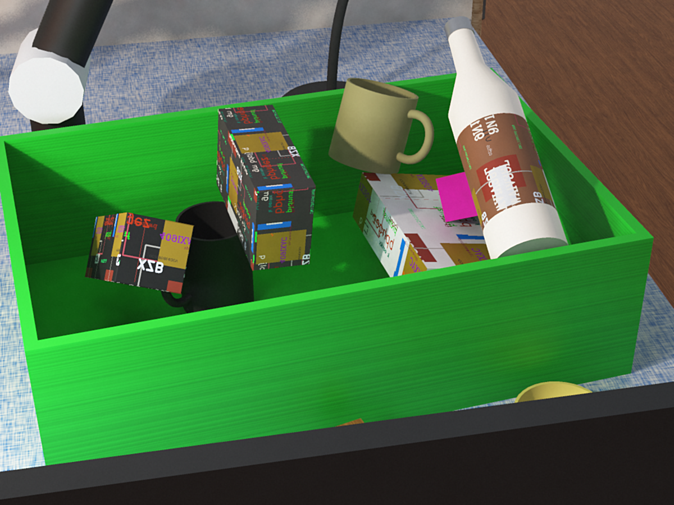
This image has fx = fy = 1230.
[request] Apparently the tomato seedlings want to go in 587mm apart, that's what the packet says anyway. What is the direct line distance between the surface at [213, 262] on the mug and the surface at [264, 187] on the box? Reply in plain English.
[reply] The segment joining the surface at [213, 262] on the mug and the surface at [264, 187] on the box has a length of 142mm.
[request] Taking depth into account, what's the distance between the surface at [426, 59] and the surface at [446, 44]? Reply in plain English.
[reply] The direct distance between the surface at [426, 59] and the surface at [446, 44] works out to 69mm.
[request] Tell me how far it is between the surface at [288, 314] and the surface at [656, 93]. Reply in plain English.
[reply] Straight-line distance, the surface at [288, 314] to the surface at [656, 93]: 2717mm.
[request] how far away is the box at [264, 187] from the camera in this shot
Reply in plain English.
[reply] Relative to the camera, the box at [264, 187] sits at a depth of 1213mm.
